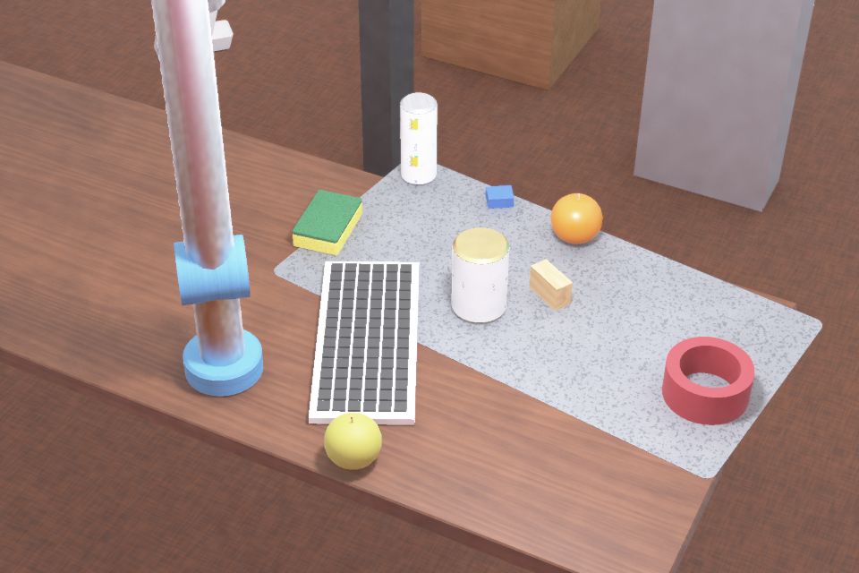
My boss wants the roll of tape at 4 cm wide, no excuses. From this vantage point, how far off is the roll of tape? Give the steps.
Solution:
Physical span ≈ 10.7 cm
Edges: (663, 373), (751, 388)
Span in the image = √((751 − 663)² + (388 − 373)²) = 89 px
Focal length ≈ 1450 px
Distance from the camera = focal length × physical span ÷ span in the image = 1450 × 10.7 ÷ 89 = 174.3 cm
